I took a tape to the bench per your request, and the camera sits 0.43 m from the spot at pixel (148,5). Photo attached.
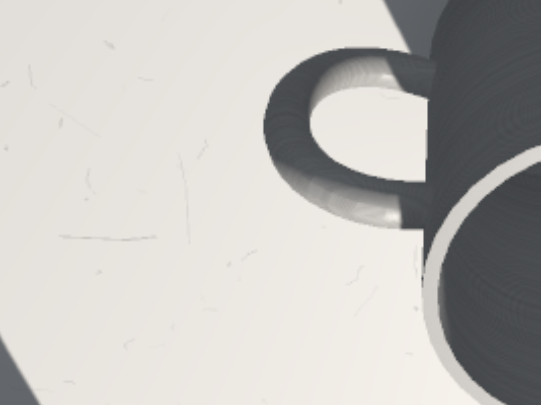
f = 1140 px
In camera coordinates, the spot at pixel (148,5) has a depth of 0.43 m.
